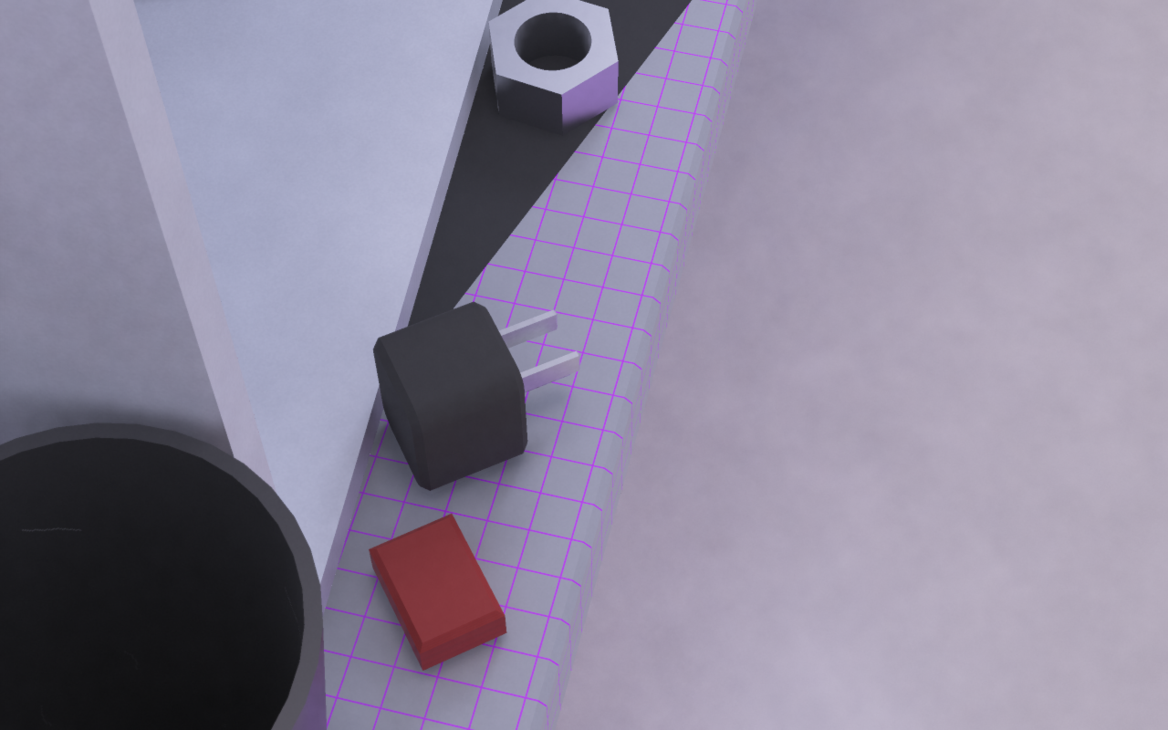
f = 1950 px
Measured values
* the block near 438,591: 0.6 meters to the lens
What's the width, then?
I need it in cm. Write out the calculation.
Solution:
Distance ≈ 60.0 cm, as given
Edges: (394, 612), (480, 570)
Size in the image = √((480 − 394)² + (612 − 570)²) = 96 px
True size = distance × size in the image / focal length = 60.0 × 96 / 1950 = 3.0 cm
